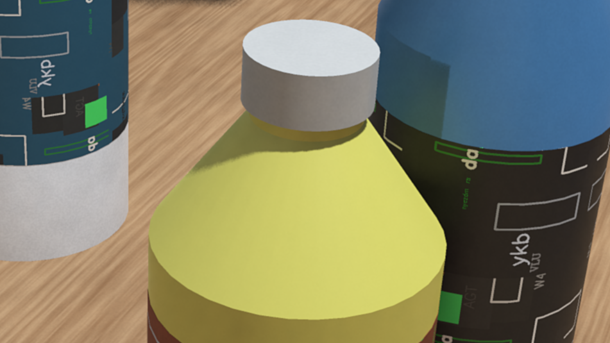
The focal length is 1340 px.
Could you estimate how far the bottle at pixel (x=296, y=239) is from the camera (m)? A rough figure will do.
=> 0.29 m
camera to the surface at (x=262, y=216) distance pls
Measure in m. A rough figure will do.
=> 0.29 m
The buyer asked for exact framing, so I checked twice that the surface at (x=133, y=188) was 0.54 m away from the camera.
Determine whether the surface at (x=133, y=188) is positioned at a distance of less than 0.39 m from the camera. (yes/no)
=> no
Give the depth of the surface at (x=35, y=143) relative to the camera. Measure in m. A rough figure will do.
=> 0.47 m
